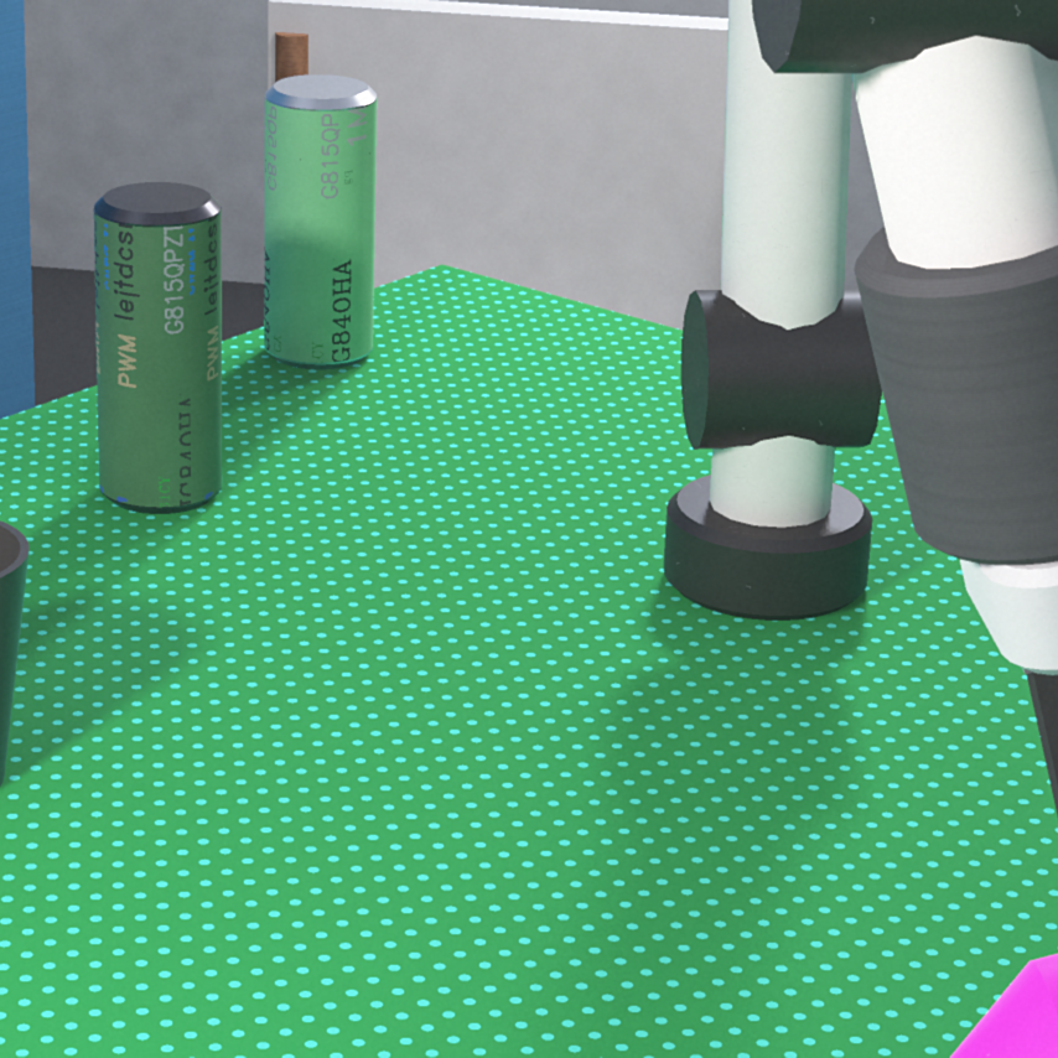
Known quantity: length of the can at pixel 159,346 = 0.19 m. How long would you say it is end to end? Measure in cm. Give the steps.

True span: about 19.0 cm (your figure)
No estimate is needed, so the answer is 19.0 cm.
